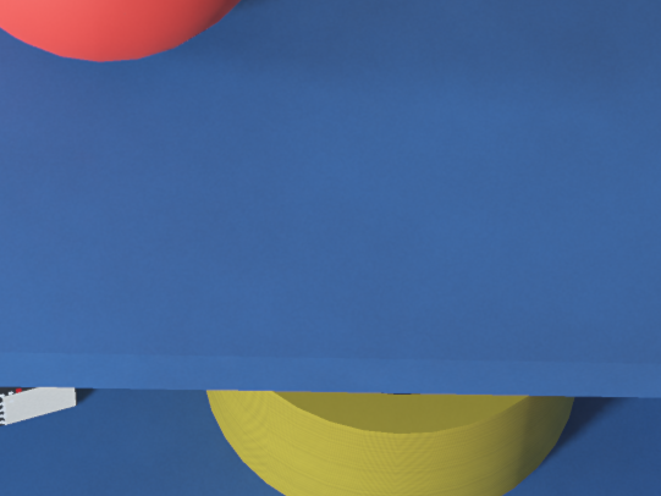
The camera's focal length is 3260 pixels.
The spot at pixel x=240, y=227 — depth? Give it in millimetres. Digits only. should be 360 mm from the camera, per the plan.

703

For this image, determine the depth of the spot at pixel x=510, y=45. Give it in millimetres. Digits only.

731

